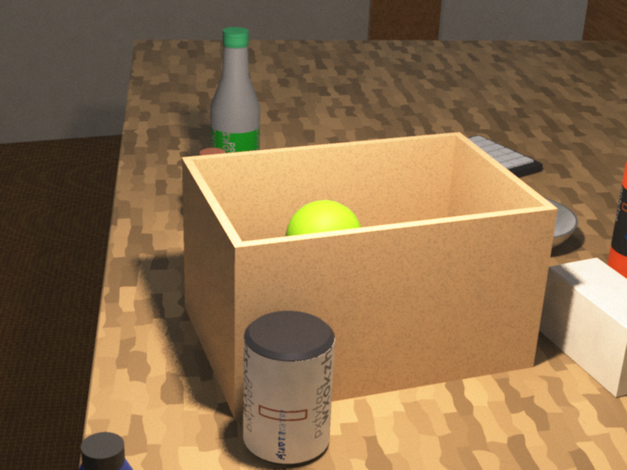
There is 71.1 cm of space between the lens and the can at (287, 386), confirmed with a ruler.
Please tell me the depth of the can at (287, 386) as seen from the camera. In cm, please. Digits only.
71.1
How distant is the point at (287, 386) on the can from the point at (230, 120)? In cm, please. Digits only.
41.7
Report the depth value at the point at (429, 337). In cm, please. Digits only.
82.1
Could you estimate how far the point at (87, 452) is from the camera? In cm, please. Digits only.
62.2
